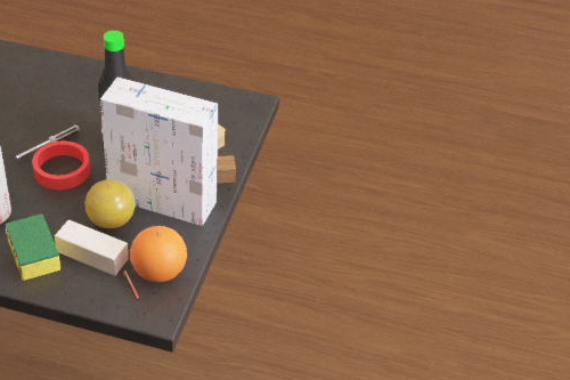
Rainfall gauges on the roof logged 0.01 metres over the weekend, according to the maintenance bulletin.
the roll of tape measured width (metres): 0.09
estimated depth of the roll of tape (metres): 1.69
